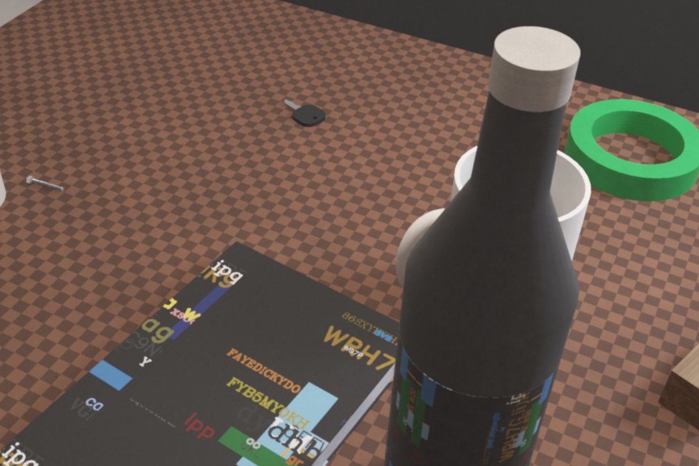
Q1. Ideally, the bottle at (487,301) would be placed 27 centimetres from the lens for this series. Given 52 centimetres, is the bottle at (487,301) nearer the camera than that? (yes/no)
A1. Yes

